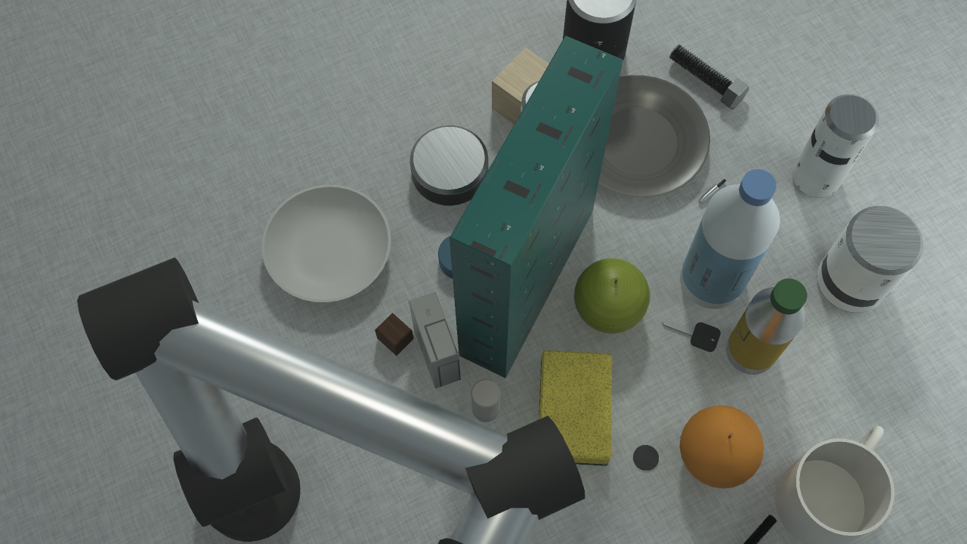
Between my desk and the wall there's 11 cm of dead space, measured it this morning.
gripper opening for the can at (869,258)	7.4 cm
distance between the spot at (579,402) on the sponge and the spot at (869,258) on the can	31.2 cm
